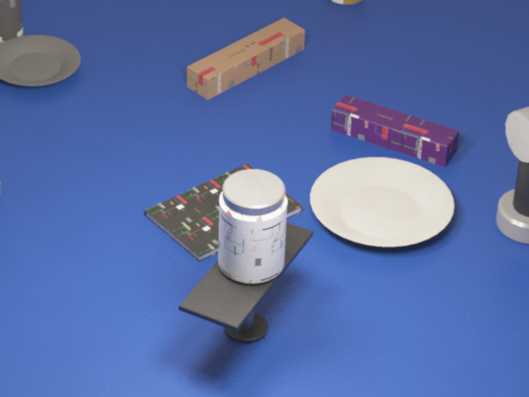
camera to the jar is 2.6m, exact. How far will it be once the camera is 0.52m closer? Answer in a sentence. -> That would be 2.08m.
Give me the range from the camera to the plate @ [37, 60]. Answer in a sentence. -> The camera is 3.34m from the plate @ [37, 60].
